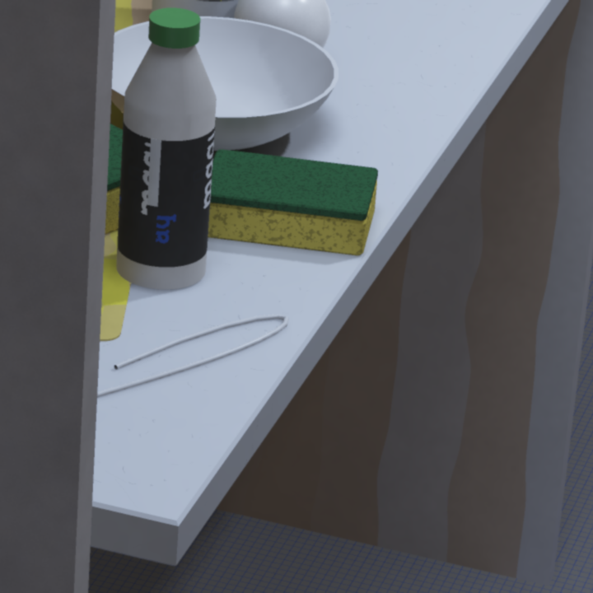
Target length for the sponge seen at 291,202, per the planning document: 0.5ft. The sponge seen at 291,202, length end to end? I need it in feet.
Roughly 0.3ft at its longest.
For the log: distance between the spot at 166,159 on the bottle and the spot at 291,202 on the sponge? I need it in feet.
Roughly 0.4ft in a straight line.
